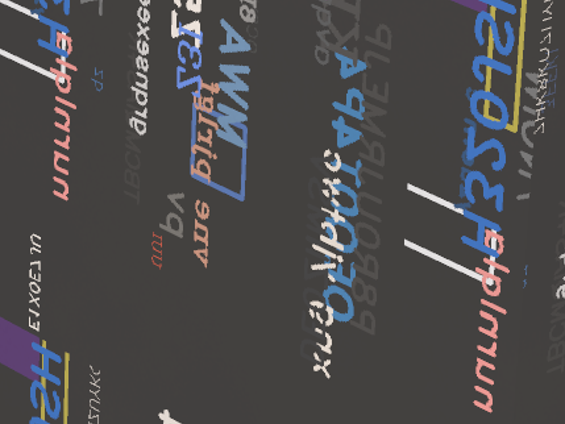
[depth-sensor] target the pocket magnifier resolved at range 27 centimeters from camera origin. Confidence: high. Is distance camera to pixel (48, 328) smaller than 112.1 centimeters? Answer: Yes.
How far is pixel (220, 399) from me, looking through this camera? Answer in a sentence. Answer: I'd say 73.7 centimeters.
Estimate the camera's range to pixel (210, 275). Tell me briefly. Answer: Roughly 73.1 centimeters from the viewpoint.
